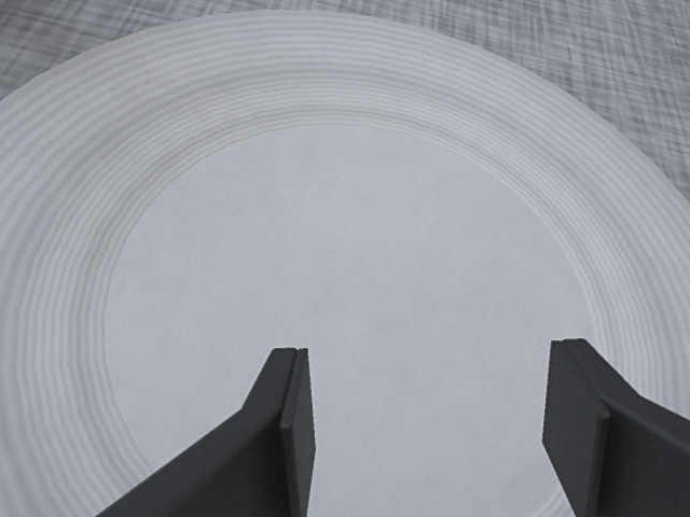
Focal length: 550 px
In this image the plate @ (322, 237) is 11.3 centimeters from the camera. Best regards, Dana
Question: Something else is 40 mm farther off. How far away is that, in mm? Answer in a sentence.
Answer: That would be 153 mm.

